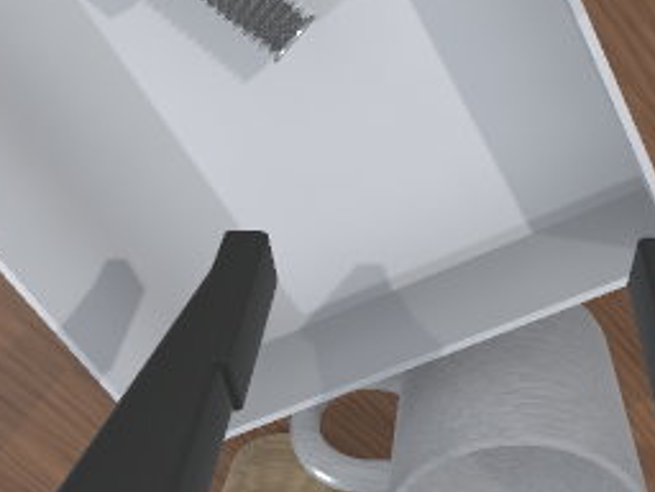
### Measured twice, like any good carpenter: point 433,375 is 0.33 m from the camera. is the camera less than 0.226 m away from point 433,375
No.

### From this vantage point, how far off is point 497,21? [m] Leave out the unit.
0.283

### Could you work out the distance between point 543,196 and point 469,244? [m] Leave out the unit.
0.047

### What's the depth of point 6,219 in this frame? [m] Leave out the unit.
0.334

